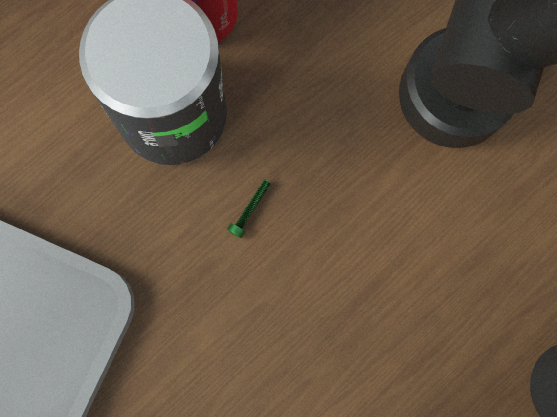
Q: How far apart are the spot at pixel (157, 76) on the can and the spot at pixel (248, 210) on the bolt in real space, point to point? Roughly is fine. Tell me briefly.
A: About 5 inches apart.
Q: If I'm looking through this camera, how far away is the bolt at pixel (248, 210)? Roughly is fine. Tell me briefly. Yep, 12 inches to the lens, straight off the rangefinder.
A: 12 inches from the camera.
